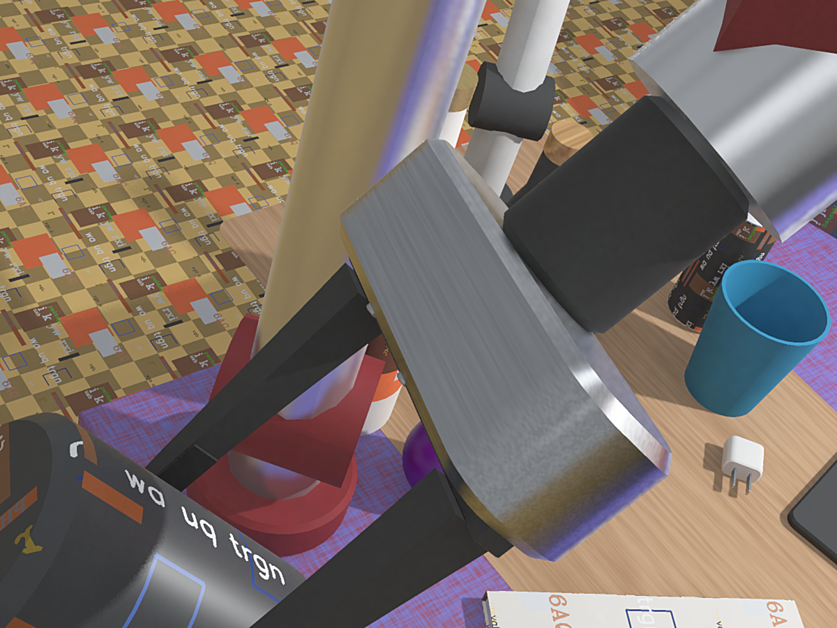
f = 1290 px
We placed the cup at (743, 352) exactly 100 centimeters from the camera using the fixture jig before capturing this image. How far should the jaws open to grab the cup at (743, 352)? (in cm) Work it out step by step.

Distance = 100.0 cm (your figure)
Edges: (713, 302), (785, 374)
Apparent span = √((785 − 713)² + (374 − 302)²) = 102 px
Real span = distance × apparent span / focal length = 100.0 × 102 / 1290 = 7.9 cm
